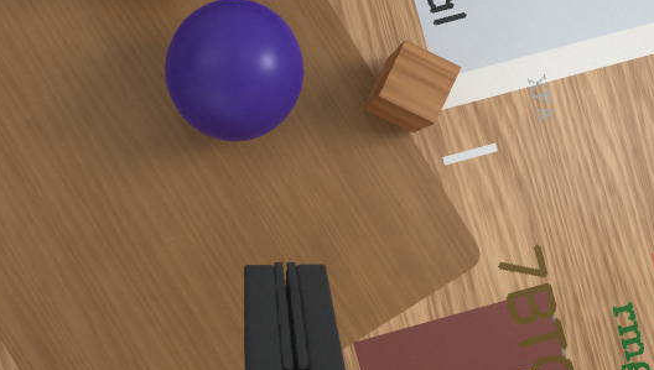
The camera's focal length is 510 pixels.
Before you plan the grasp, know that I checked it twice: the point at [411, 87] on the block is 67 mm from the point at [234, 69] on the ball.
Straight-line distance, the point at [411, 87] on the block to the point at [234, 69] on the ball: 67 mm.
